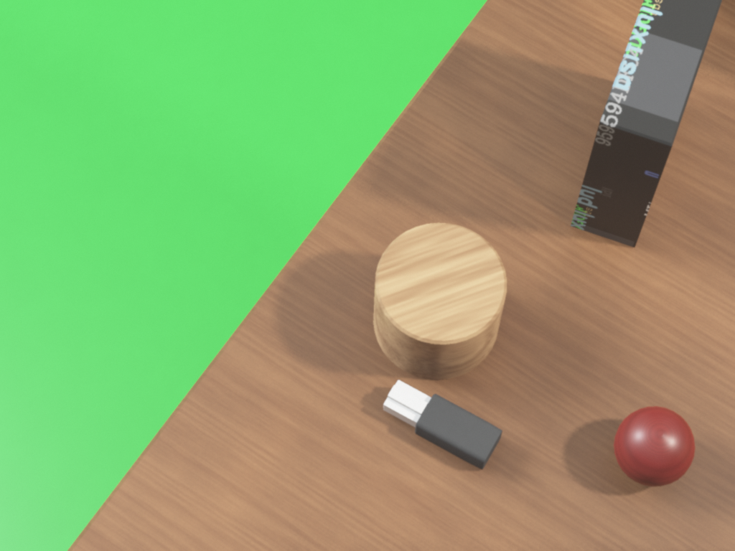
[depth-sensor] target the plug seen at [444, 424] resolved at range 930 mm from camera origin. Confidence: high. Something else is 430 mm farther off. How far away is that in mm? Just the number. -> 1360
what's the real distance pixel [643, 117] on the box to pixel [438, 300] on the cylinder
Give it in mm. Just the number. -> 138
